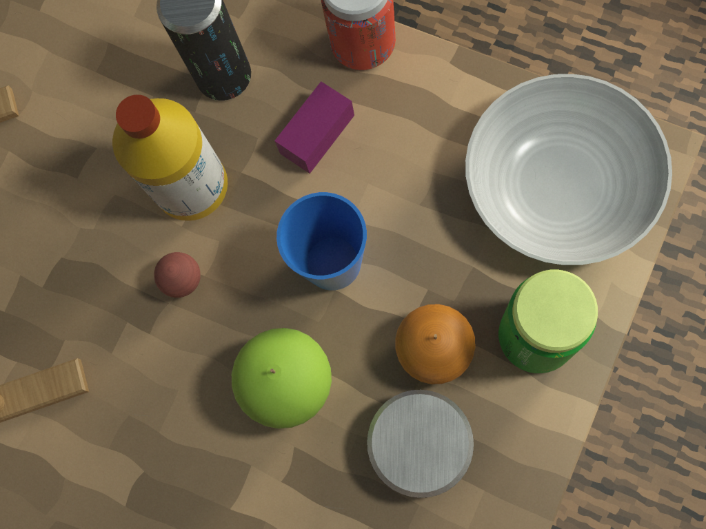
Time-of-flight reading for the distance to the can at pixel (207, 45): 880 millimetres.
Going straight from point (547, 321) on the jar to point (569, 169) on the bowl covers 239 millimetres.
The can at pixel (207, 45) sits 880 millimetres from the camera.
